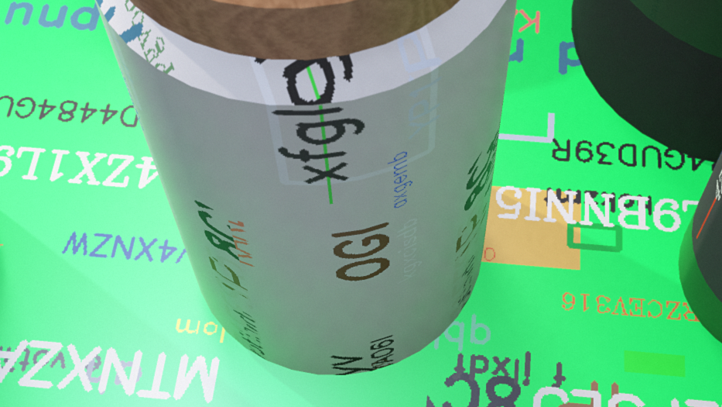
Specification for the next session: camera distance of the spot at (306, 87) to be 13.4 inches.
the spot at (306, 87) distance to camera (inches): 6.3
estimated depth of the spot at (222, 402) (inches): 10.1
